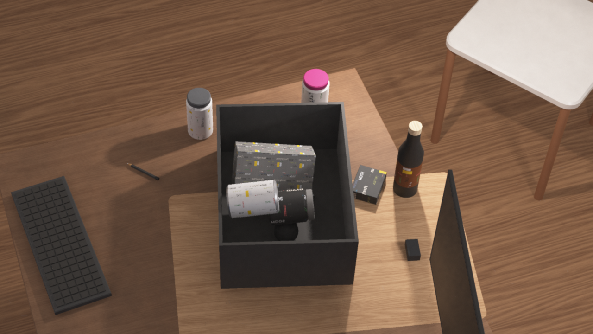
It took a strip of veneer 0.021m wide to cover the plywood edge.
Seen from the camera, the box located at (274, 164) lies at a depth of 2.75m.
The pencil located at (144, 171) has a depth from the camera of 2.9m.
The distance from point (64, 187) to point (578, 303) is 1.58m.
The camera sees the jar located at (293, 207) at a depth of 2.7m.
